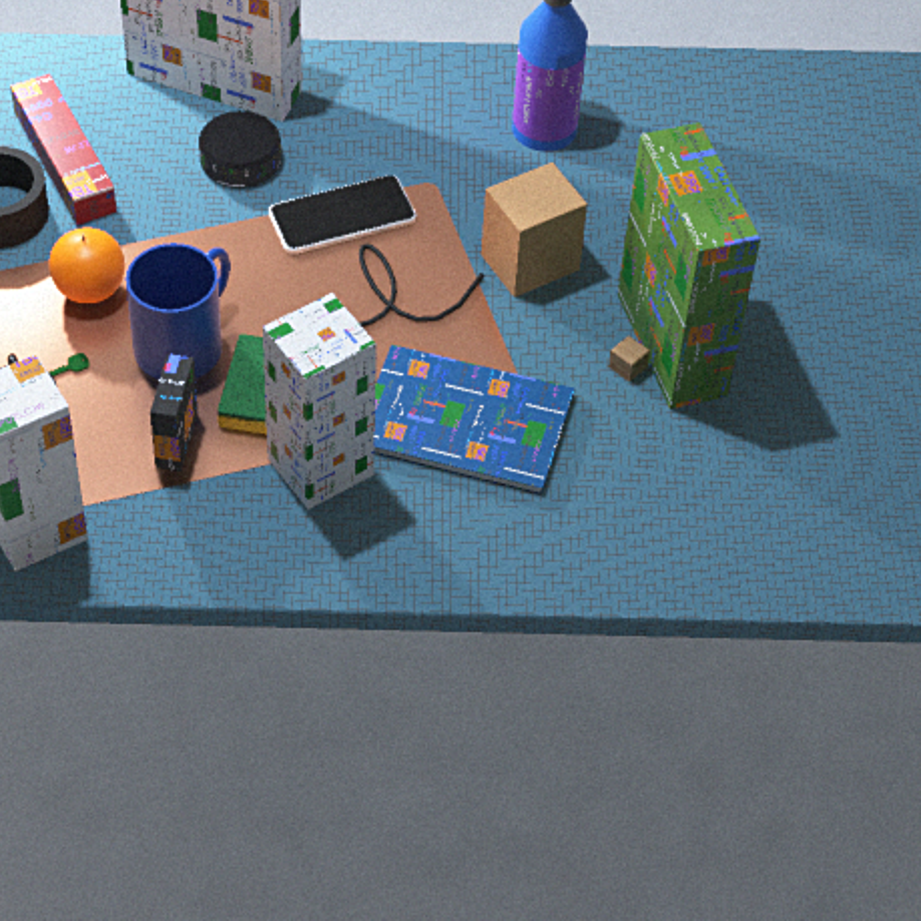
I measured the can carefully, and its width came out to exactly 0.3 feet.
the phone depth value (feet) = 8.7
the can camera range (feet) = 8.7
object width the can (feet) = 0.3
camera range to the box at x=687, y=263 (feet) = 7.6
